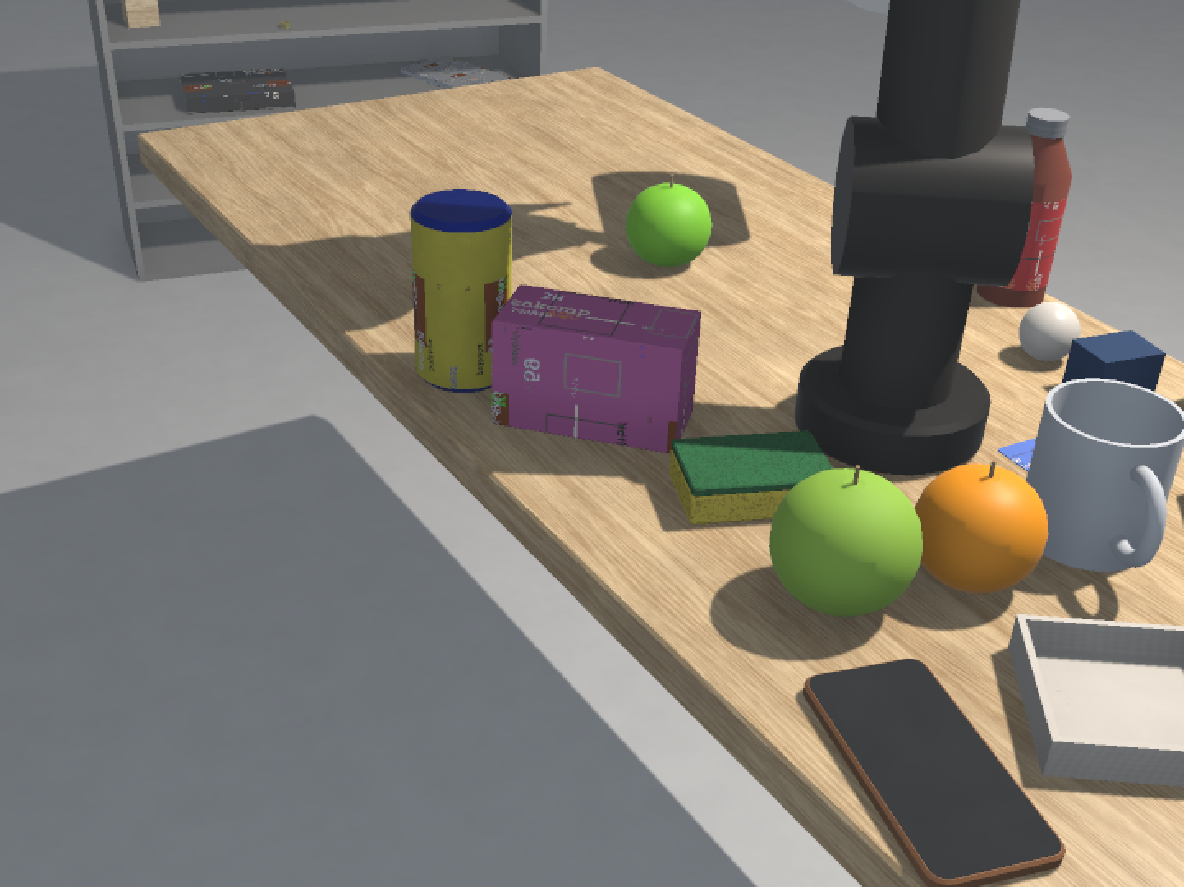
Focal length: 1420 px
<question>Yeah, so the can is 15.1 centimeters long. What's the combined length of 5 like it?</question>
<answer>75.5 centimeters</answer>
